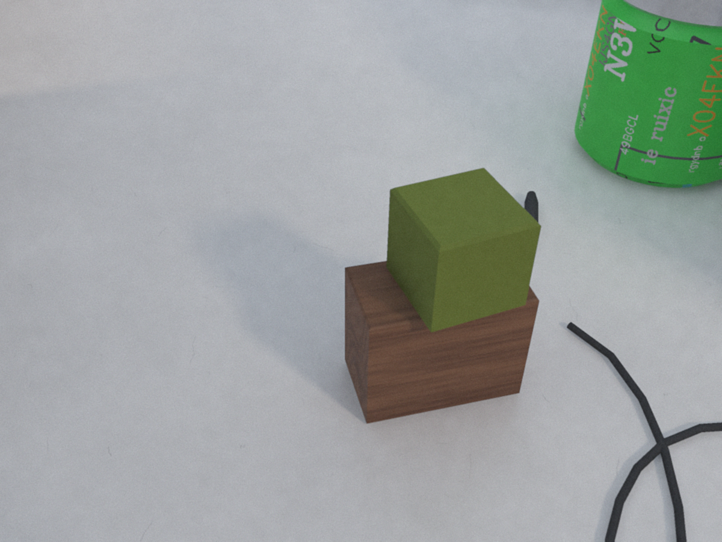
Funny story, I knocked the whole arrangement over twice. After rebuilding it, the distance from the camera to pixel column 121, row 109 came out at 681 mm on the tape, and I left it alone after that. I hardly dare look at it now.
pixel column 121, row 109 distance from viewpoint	681 mm
